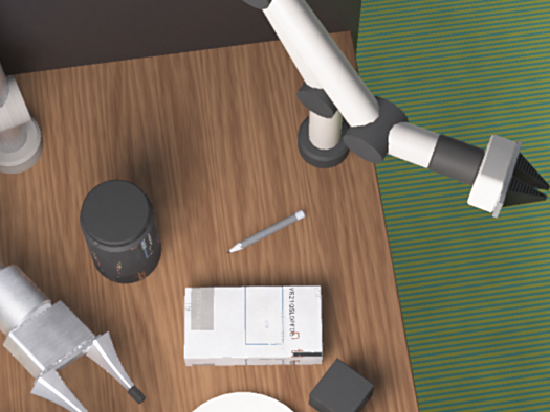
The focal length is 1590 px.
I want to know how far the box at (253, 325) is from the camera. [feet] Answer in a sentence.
The box at (253, 325) has a depth from the camera of 6.4 ft.
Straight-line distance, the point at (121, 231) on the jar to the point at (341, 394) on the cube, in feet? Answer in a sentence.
Measured in 3D, the distance from the point at (121, 231) on the jar to the point at (341, 394) on the cube is 1.1 ft.
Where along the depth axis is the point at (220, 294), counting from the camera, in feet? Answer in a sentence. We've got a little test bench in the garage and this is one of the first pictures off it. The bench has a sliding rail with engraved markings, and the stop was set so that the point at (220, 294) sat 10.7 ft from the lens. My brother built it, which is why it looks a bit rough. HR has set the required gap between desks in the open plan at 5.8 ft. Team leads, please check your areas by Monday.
The point at (220, 294) has a depth from the camera of 10.7 ft.
